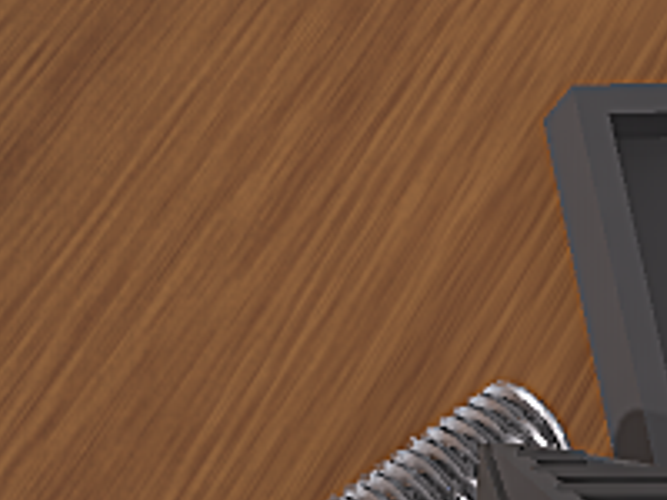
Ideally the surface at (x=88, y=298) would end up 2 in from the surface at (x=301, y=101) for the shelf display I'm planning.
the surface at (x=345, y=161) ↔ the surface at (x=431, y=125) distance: 0.7 in
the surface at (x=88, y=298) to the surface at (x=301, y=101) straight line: 2.1 in
